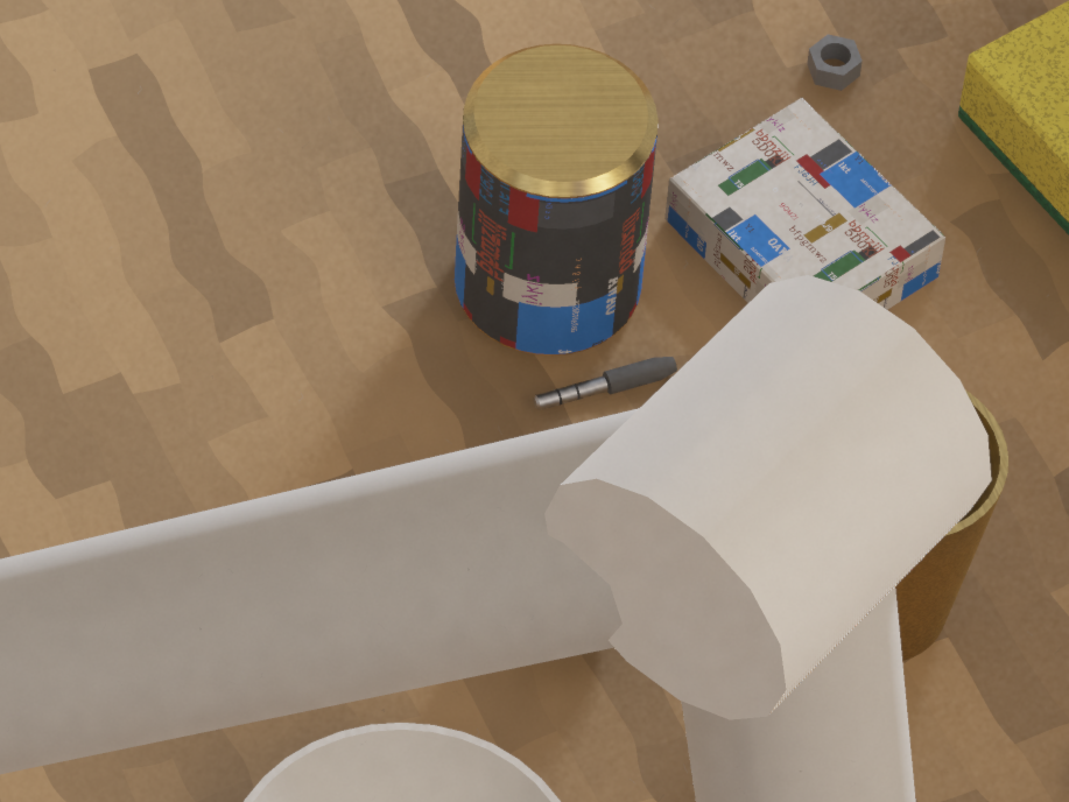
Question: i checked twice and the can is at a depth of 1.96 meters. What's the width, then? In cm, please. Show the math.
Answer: Depth: about 196.0 cm, as given
Edge pixels: (459, 194), (649, 204)
Size in the image = sqrt((649 - 459)^2 + (204 - 194)^2) = 190 px
Focal length: about 5130 px
True size = depth * size in the image / focal length = 196.0 * 190 / 5130 = 7.3 cm
